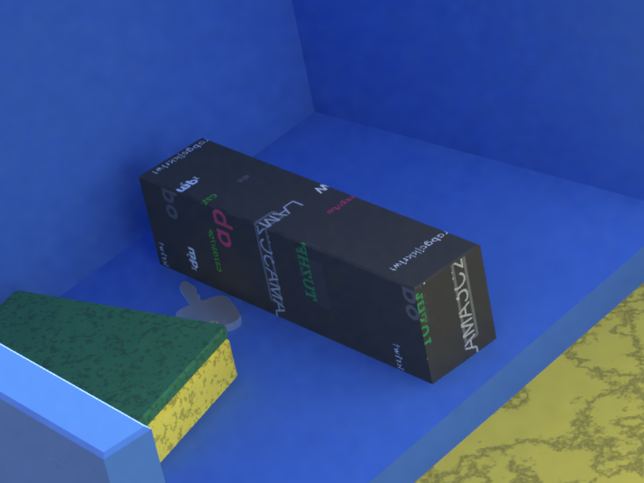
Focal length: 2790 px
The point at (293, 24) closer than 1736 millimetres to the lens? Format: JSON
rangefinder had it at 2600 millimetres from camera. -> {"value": false}
